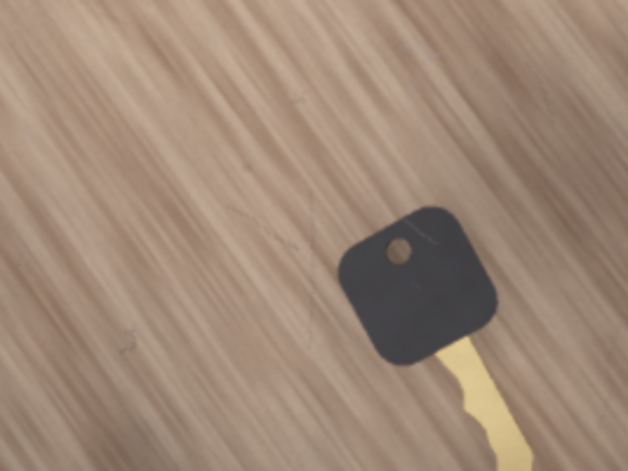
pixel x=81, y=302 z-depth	18 centimeters
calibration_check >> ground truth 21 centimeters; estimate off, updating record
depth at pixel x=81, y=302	21 centimeters
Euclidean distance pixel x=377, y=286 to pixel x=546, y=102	5 centimeters
